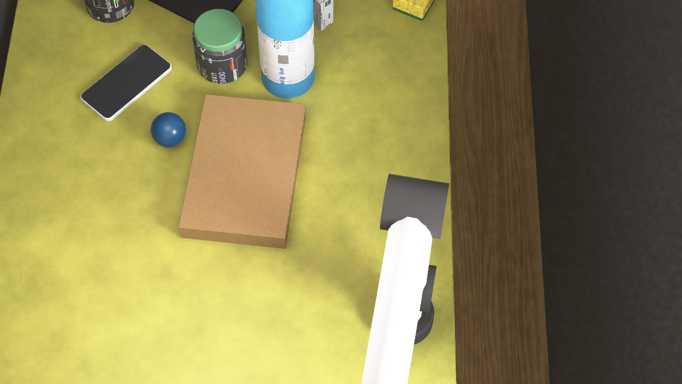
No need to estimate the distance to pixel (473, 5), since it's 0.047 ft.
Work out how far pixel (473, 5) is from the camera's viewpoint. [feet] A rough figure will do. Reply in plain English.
About 10 ft, going by the photo. Is 0.047 ft a typo?
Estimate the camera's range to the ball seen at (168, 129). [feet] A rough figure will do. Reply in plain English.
Somewhere near 7 ft.
